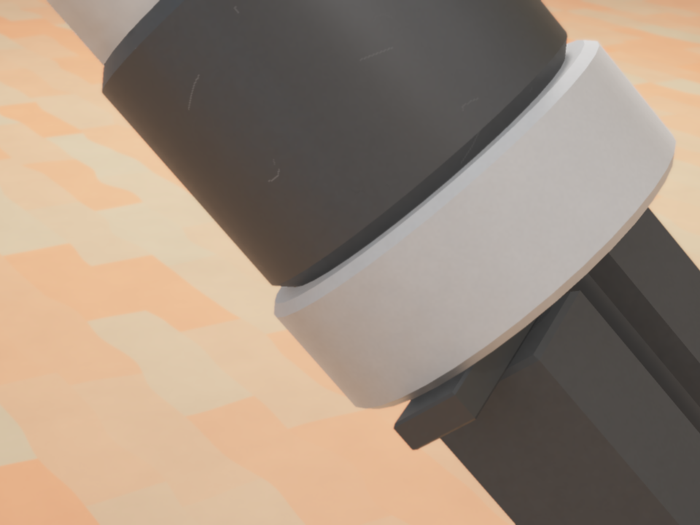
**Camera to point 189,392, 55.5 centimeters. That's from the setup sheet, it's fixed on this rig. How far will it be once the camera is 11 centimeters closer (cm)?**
44.5

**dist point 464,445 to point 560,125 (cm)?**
4.5

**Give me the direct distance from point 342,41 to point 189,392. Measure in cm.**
41.6

